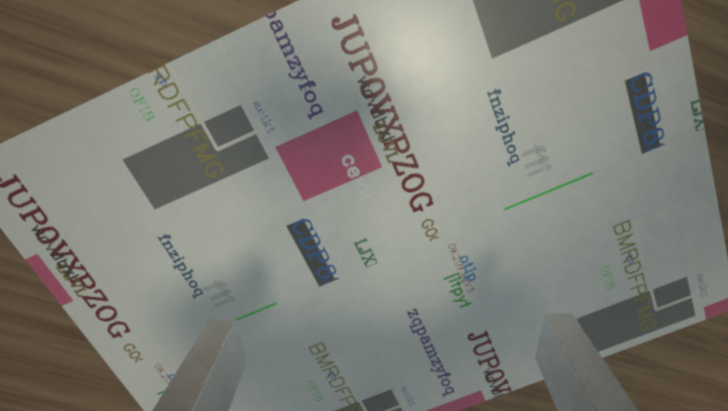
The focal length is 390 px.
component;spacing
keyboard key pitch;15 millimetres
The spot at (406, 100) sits 160 millimetres from the camera.
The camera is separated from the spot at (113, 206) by 175 millimetres.
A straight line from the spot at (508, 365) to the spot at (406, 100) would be 143 millimetres long.
